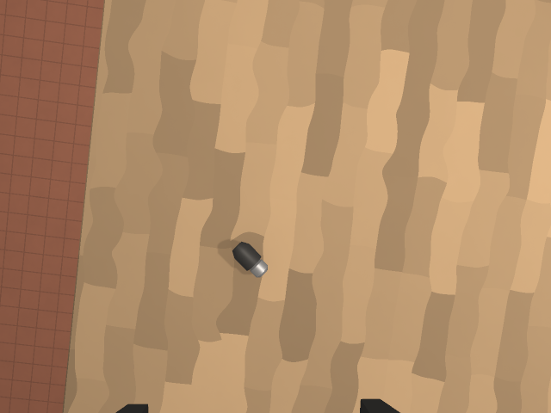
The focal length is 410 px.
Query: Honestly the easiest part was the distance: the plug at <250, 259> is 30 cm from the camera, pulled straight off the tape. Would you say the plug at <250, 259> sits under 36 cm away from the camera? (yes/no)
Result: yes
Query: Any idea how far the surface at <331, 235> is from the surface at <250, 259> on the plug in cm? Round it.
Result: 7 cm
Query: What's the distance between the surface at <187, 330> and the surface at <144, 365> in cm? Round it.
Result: Straight line: 4 cm.
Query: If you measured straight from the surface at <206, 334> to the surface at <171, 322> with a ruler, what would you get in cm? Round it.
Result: It comes to 3 cm.
